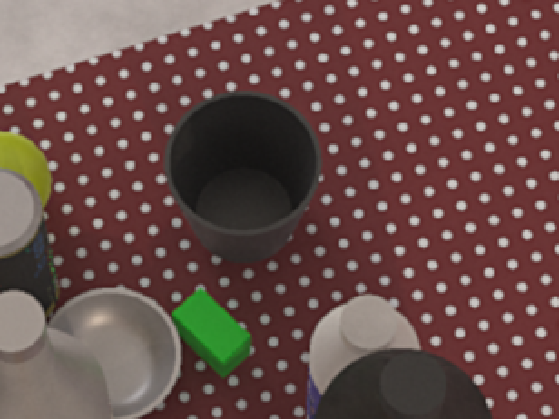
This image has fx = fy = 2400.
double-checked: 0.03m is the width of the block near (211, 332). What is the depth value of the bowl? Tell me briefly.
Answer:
The bowl is at a depth of 1.49m.
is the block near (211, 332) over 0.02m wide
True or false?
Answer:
true
